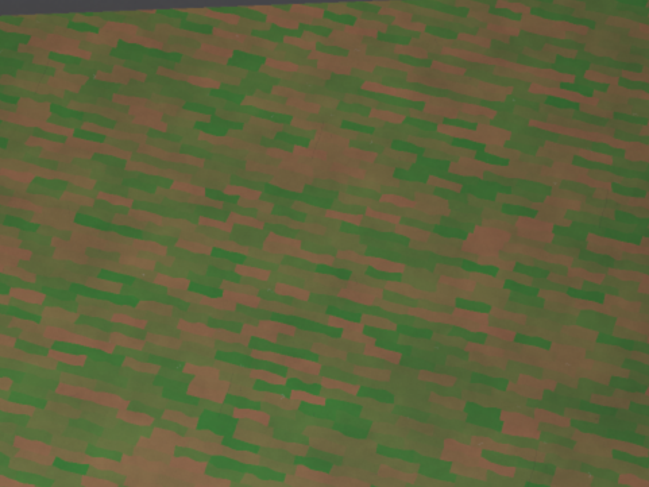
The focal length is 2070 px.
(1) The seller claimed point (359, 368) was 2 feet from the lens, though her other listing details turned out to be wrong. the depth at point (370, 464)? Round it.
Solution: about 5 feet
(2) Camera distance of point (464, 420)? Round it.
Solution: about 5 feet
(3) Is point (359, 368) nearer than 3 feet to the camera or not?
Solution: no
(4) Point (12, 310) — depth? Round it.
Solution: about 5 feet
